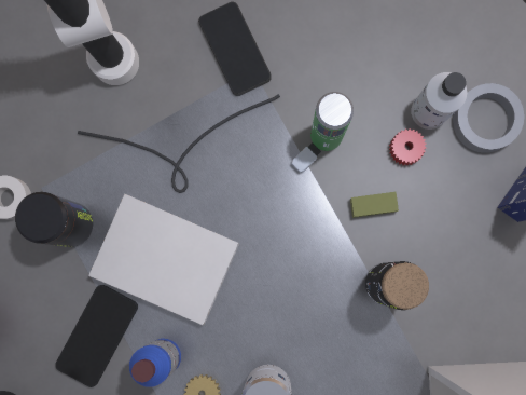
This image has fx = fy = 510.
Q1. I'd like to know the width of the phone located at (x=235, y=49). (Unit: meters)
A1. approx. 0.069 meters

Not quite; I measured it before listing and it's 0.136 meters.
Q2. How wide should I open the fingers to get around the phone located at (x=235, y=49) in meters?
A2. 0.136 meters

